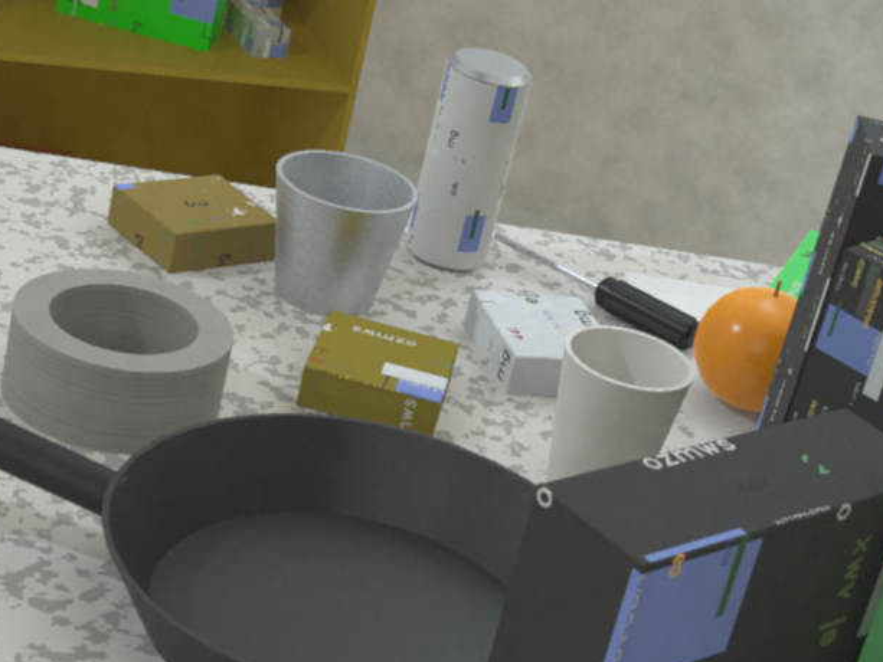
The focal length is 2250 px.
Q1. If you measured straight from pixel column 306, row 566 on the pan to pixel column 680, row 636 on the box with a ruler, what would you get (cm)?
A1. about 25.6 cm

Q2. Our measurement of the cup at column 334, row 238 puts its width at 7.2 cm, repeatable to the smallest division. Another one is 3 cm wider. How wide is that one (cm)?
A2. 10.2 cm

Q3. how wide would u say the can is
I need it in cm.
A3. about 5.1 cm

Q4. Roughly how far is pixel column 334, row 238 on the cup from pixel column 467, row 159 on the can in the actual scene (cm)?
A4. about 12.9 cm

